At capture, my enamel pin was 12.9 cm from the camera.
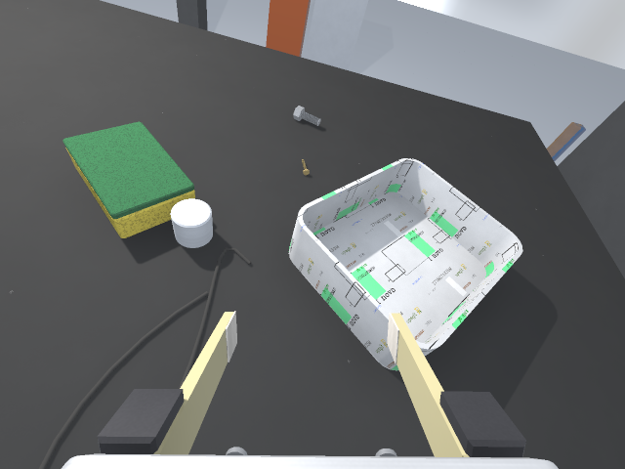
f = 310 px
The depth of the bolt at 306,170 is 34.9 cm.
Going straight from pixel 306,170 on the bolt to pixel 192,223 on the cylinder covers 14.8 cm.
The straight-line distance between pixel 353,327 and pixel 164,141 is 27.6 cm.
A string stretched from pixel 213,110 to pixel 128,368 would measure 30.8 cm.
